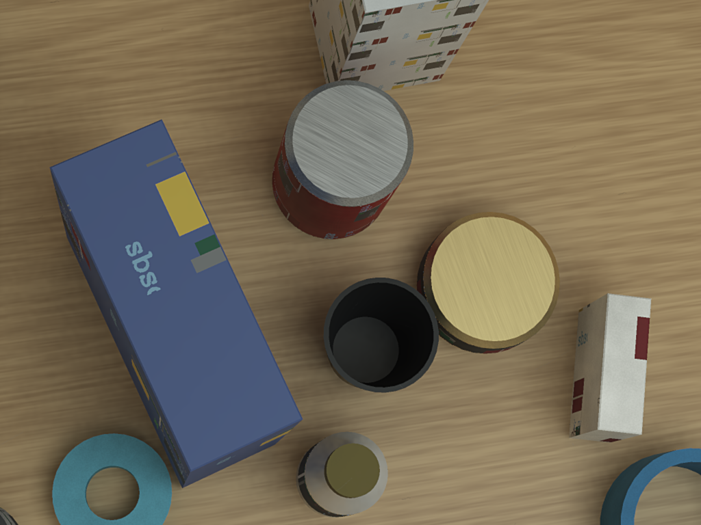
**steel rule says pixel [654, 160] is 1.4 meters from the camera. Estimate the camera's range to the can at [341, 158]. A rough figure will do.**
1.23 meters.

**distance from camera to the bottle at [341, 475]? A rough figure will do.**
The depth is 1.2 meters.

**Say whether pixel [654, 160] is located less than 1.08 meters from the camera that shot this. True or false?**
False

